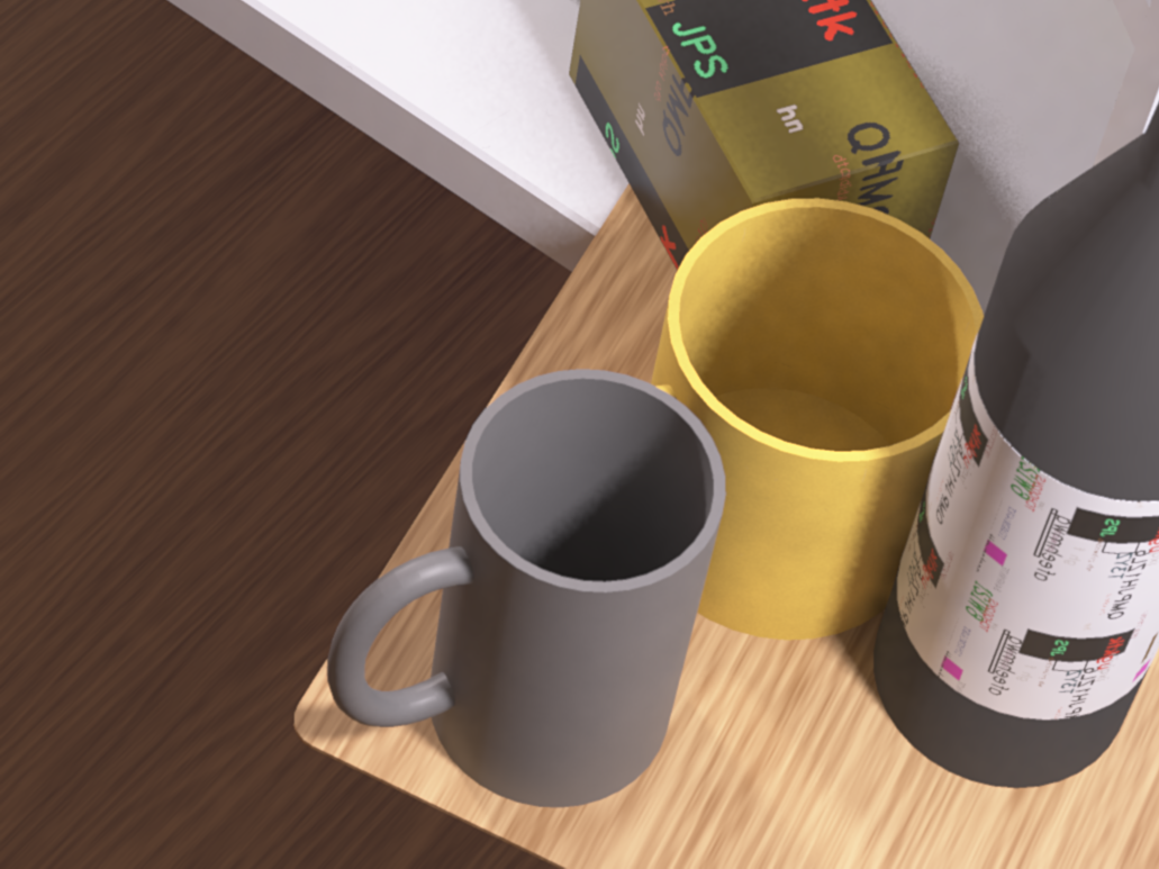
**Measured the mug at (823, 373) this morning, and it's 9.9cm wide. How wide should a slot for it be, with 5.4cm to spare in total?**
15.3cm

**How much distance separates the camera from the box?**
127.5cm

